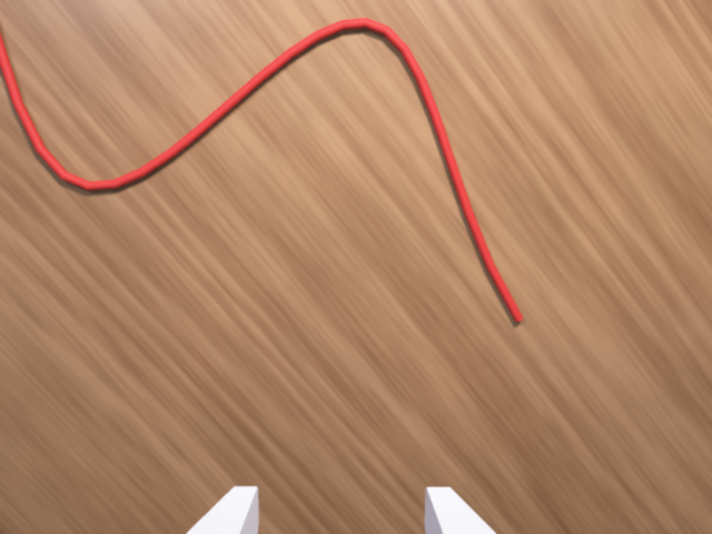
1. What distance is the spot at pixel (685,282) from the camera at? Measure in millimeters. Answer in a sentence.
Measured from the camera, the spot at pixel (685,282) is 380 millimeters away.
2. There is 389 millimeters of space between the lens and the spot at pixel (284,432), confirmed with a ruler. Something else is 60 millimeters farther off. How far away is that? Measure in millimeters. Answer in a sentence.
It works out to 449 millimeters.
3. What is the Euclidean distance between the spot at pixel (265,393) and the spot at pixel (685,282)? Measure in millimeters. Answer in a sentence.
A string stretched from the spot at pixel (265,393) to the spot at pixel (685,282) would measure 254 millimeters.
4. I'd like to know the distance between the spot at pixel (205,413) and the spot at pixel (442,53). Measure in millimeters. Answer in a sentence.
The segment joining the spot at pixel (205,413) and the spot at pixel (442,53) has a length of 245 millimeters.
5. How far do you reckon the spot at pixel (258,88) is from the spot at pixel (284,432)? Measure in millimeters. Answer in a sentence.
The vector from the spot at pixel (258,88) to the spot at pixel (284,432) has a length of 199 millimeters.
